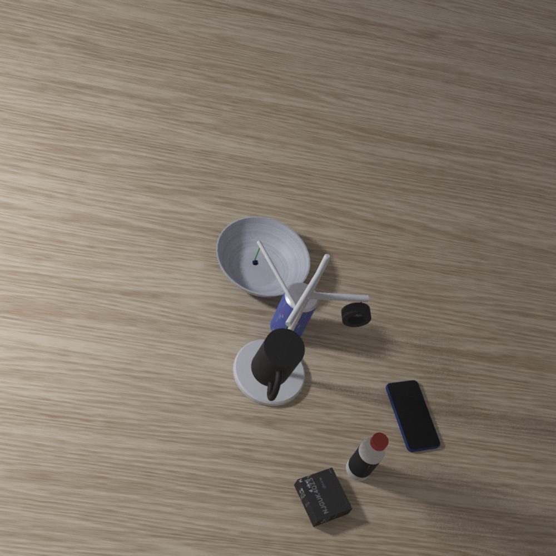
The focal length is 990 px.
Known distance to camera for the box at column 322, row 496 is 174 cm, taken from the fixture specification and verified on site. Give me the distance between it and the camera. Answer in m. 1.74 meters
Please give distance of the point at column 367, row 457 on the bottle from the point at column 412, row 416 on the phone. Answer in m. 0.2 meters
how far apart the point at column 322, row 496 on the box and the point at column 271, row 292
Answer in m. 0.44 meters
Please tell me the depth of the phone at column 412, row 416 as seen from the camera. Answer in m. 1.9 meters
